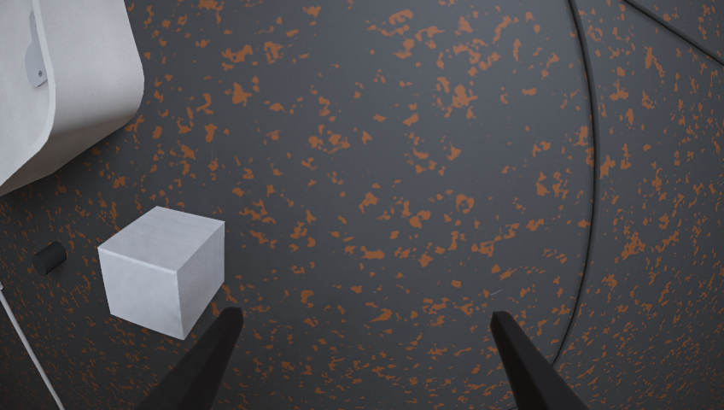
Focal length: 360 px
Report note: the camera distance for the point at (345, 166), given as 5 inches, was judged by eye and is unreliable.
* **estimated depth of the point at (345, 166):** 6 inches
